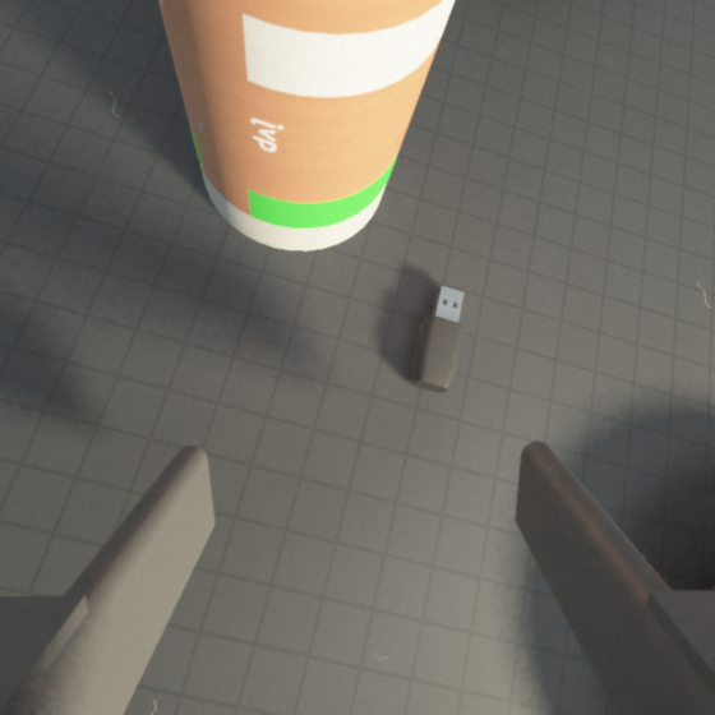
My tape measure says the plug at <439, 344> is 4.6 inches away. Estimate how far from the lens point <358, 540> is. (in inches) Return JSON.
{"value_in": 4.4}
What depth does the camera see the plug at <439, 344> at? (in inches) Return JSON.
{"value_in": 4.6}
